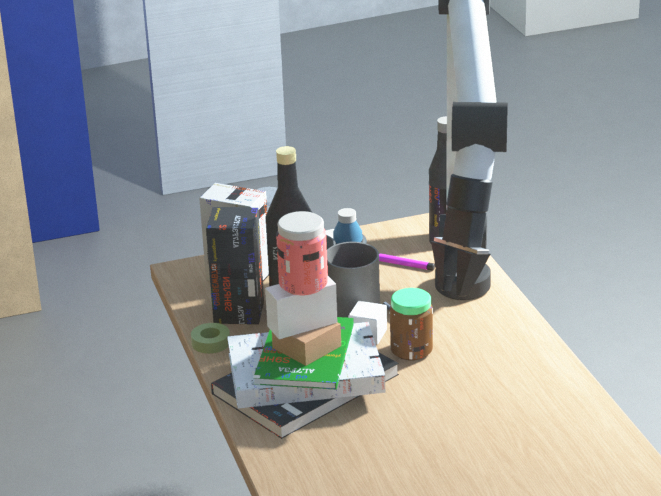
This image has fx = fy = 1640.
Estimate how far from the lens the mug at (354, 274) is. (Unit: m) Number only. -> 2.6
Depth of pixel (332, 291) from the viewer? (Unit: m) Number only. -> 2.42
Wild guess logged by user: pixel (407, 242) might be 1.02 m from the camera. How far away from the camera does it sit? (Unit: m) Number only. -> 2.88
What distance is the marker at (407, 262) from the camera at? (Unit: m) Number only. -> 2.8
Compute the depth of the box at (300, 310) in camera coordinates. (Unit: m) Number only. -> 2.41
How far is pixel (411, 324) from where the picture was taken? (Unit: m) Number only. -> 2.51
